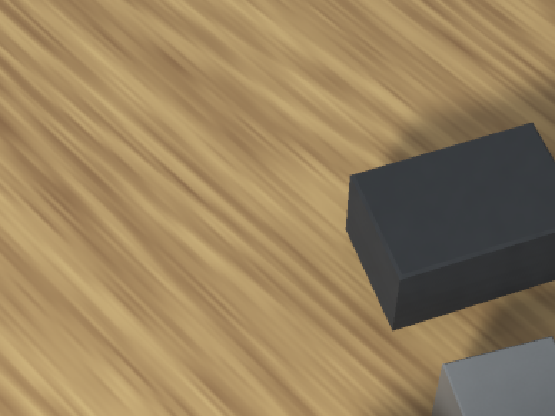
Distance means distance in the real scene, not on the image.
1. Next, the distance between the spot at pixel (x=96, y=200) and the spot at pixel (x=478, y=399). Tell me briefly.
Around 20.2 centimetres, point to point.
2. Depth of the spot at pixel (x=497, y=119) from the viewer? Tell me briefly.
Maybe 67.8 centimetres.
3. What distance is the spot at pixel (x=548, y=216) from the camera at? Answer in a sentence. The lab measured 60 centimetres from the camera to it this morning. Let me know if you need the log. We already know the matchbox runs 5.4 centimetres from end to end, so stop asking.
The answer is 60 centimetres.
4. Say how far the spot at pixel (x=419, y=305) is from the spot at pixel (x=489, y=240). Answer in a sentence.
I get 4.1 centimetres.
